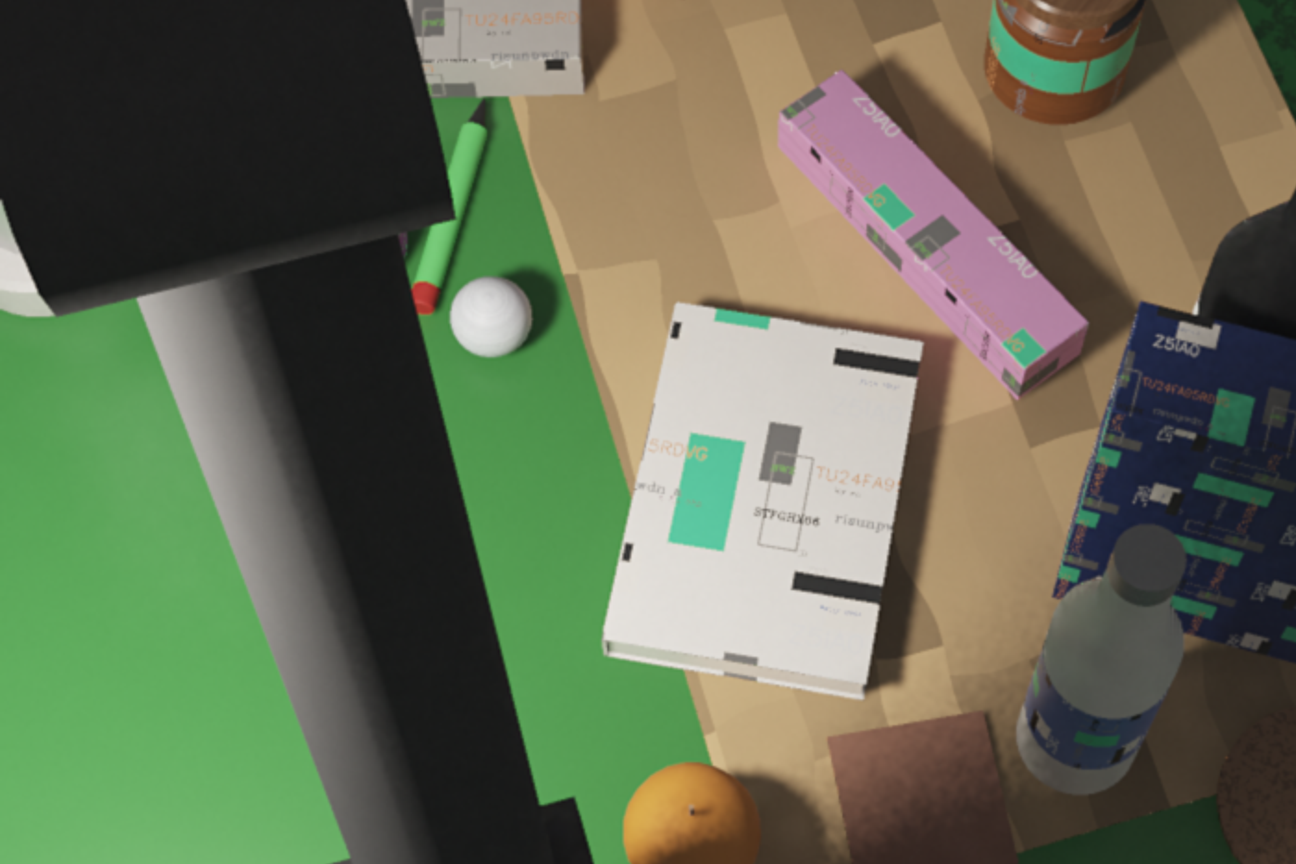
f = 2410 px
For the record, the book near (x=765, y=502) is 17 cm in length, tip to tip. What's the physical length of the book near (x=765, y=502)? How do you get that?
Real size: about 17.0 cm, as given
No estimate is needed, so the answer is 17.0 cm.
